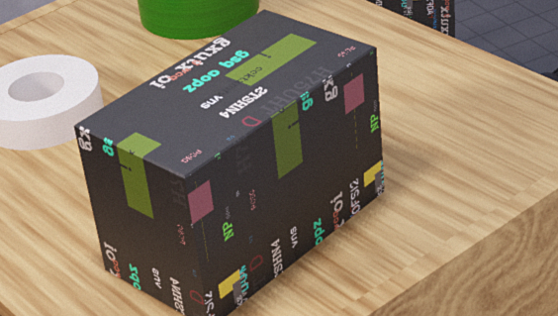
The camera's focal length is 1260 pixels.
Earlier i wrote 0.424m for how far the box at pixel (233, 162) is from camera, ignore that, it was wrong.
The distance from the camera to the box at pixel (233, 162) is 0.522m.
